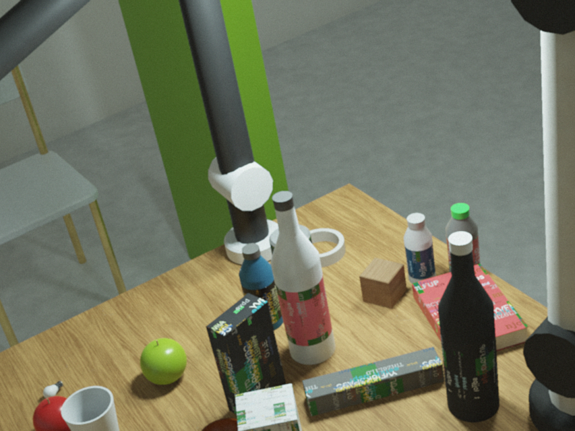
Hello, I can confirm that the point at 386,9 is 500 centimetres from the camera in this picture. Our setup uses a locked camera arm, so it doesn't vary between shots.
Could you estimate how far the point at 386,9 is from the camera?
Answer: 500 centimetres
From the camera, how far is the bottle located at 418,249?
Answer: 160 centimetres
